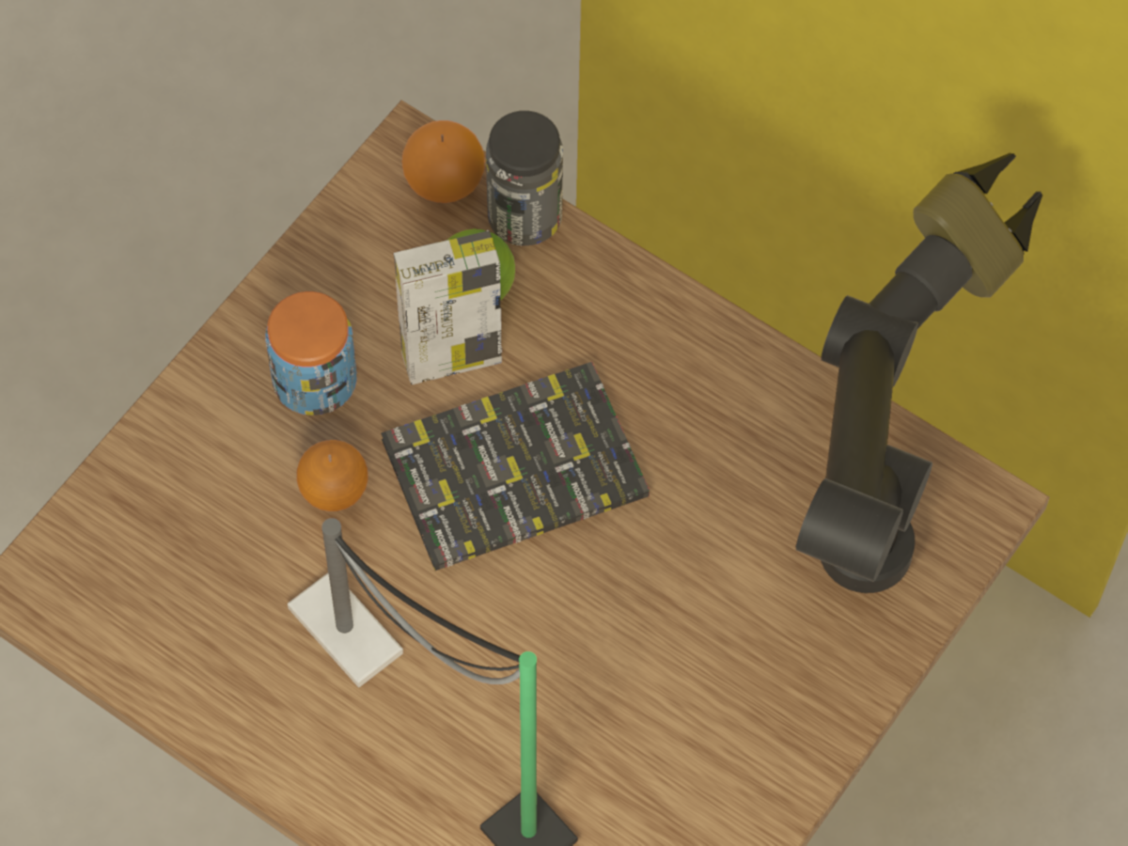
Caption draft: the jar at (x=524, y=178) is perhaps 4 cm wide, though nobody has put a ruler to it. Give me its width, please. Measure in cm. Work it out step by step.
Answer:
Depth ≈ 295.9 cm
Opposite edges: (487, 178), (562, 178)
Apparent size = 562 − 487 = 75 px
Focal length ≈ 3080 px
Actual size = depth × apparent size ÷ focal length = 295.9 × 75 ÷ 3080 = 7.2 cm
